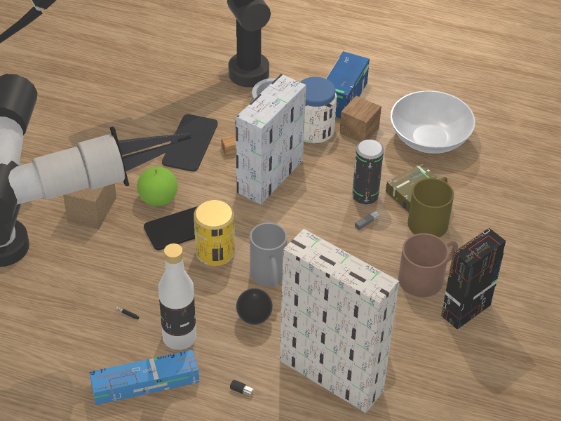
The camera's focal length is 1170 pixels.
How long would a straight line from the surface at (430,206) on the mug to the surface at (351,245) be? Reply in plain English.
Taking depth into account, the surface at (430,206) on the mug and the surface at (351,245) are 0.17 m apart.
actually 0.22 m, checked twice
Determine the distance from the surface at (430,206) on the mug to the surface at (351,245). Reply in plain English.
The vector from the surface at (430,206) on the mug to the surface at (351,245) has a length of 0.22 m.
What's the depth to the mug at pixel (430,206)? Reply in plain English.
The mug at pixel (430,206) sits 2.84 m from the camera.
